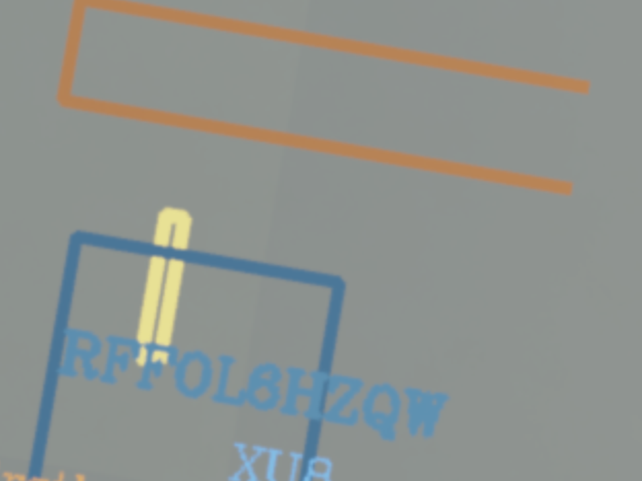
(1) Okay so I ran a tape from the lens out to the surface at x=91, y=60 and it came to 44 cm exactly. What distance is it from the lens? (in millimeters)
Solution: 440mm from the camera.
